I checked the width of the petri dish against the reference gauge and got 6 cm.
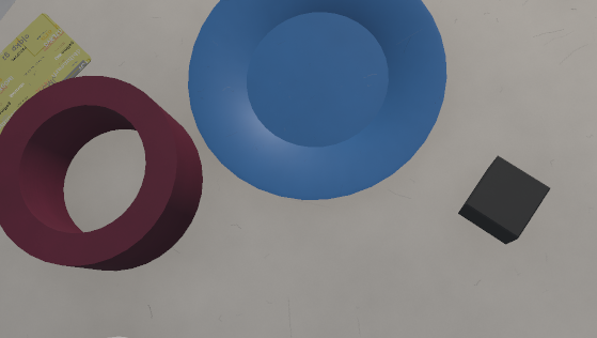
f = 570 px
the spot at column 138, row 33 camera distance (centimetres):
41
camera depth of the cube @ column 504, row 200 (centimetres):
31
